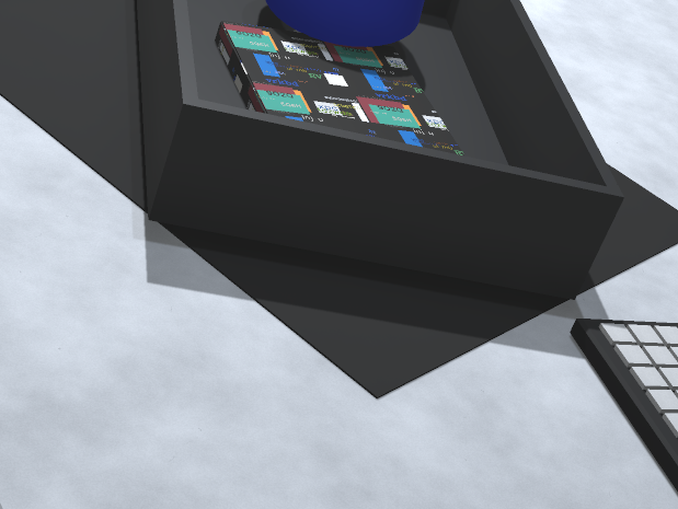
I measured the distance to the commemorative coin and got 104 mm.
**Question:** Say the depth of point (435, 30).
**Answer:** 1174 mm.

